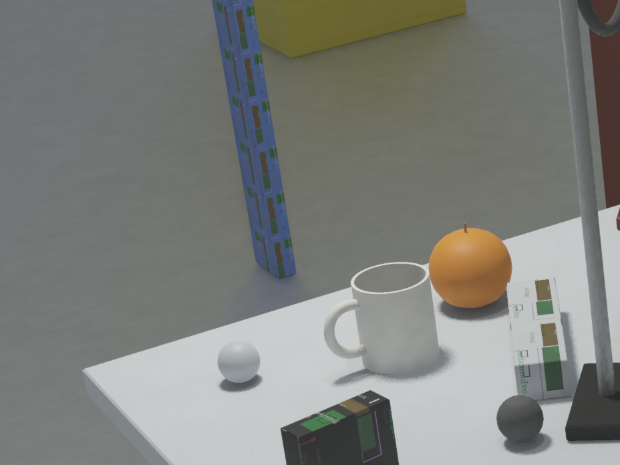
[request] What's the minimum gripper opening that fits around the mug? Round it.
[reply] 10 centimetres
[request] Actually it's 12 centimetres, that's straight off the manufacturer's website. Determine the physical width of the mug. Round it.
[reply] 12 centimetres
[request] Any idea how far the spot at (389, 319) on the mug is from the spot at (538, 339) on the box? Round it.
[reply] 16 centimetres
